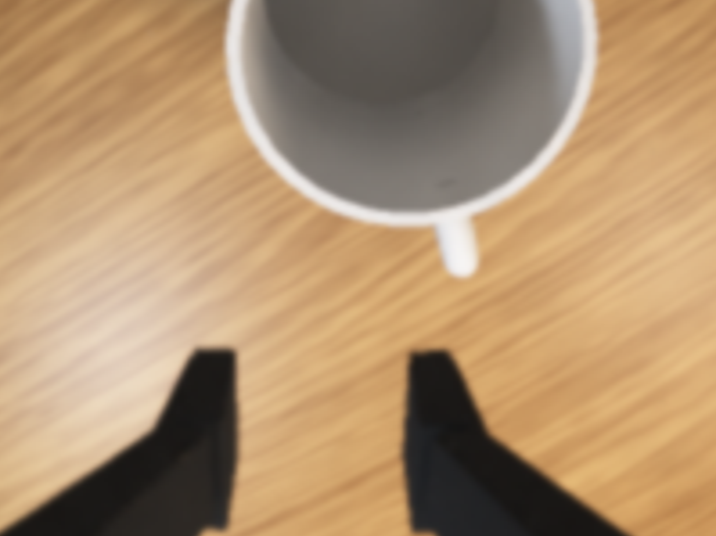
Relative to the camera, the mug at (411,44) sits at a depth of 31.1 centimetres.
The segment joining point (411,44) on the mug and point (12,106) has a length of 15.3 centimetres.
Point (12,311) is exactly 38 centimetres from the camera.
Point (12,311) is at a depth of 38 centimetres.
